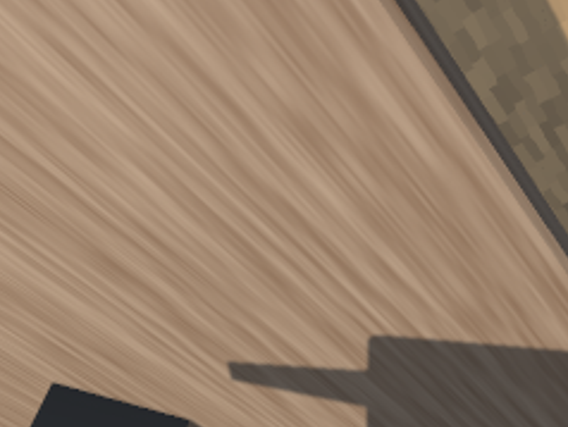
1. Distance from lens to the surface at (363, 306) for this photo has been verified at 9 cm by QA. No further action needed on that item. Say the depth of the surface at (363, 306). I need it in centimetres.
9
